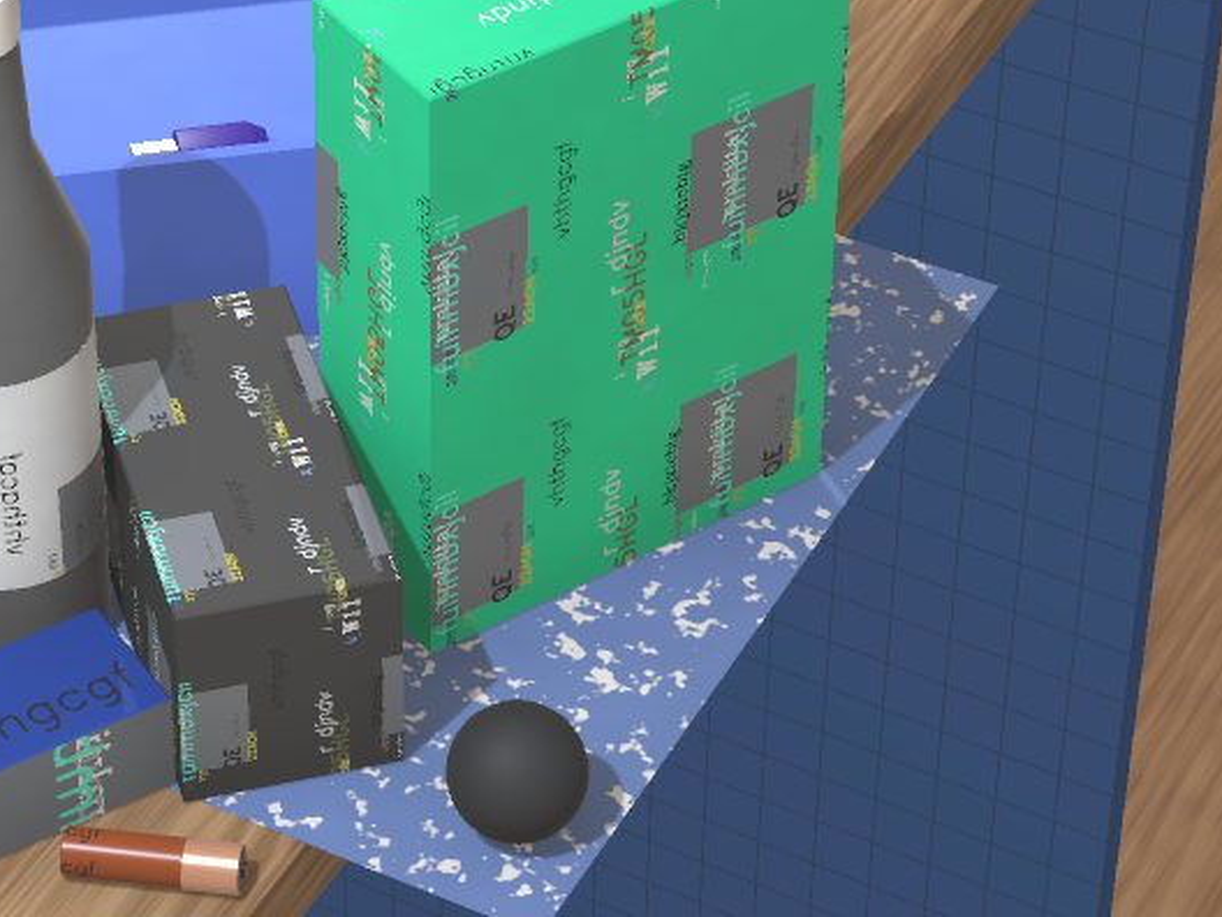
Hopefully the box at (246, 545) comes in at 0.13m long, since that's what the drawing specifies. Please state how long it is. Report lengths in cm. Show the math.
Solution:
Depth ≈ 132.3 cm
Endpoints: (202, 299), (294, 779)
Apparent size = √((294 - 202)² + (779 - 299)²) = 489 px
Focal length ≈ 4580 px
True size = depth × apparent size / focal length = 132.3 × 489 / 4580 = 14.1 cm
